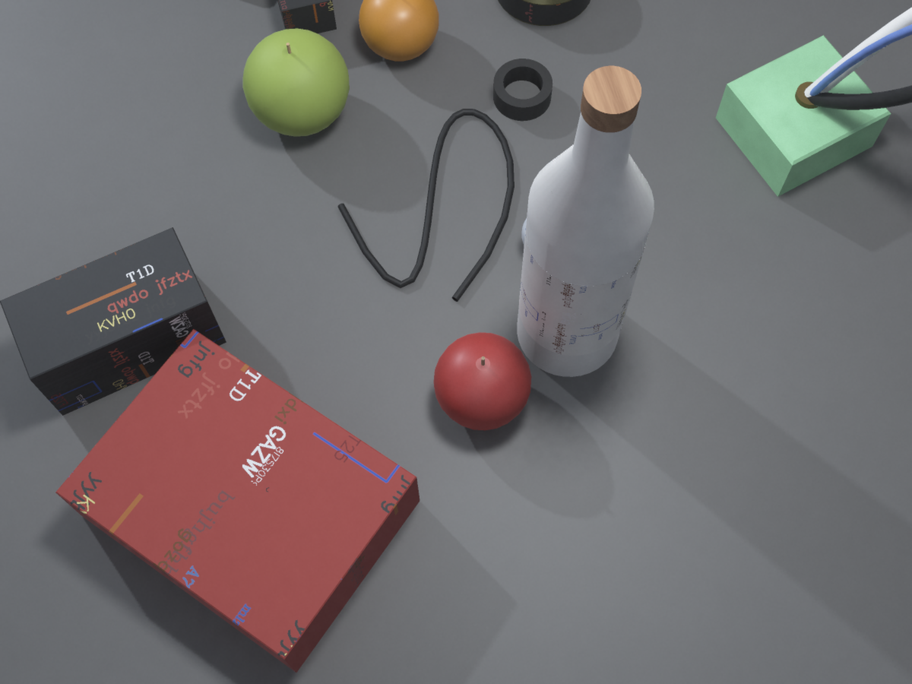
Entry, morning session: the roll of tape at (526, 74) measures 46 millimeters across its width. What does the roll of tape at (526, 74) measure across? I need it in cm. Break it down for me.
True size ~ 4.6 cm (as stated)
There's nothing to calculate: the width is 4.6 cm.
